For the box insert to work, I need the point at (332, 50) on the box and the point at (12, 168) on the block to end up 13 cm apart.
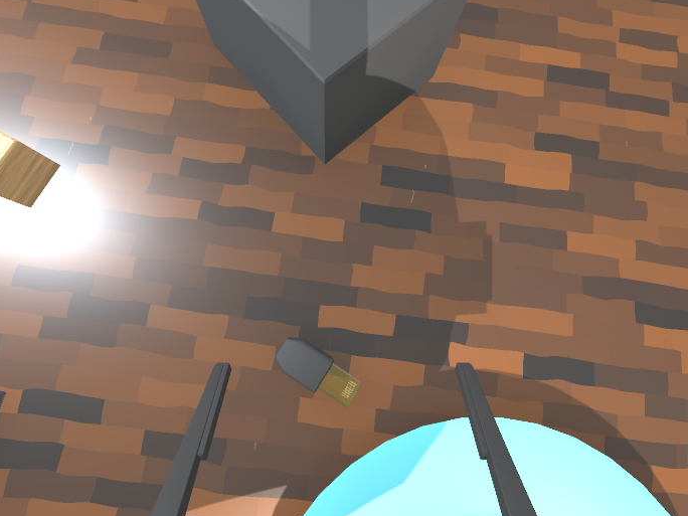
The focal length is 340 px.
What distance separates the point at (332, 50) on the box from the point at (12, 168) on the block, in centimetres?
14.4 cm
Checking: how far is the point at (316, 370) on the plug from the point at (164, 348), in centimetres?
They're about 7.1 cm apart.
